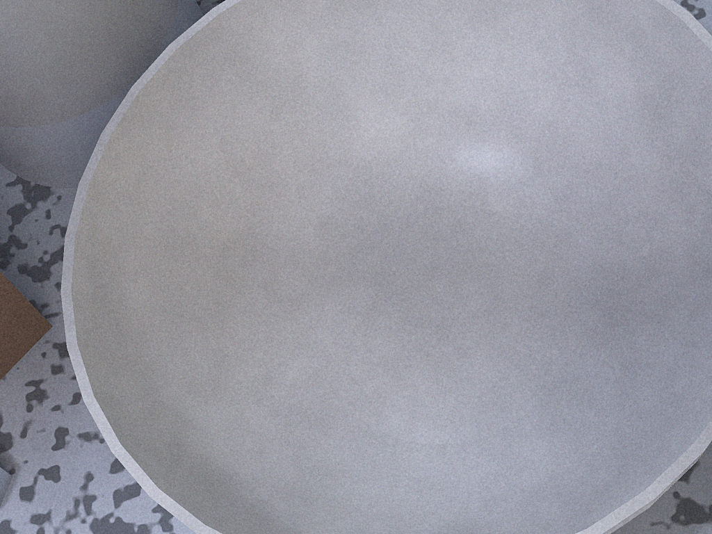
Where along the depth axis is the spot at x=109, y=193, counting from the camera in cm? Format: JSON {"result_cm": 42.9}
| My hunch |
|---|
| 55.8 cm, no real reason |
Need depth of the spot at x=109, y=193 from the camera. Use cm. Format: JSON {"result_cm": 42.9}
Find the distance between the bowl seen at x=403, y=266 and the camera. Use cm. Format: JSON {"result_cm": 46}
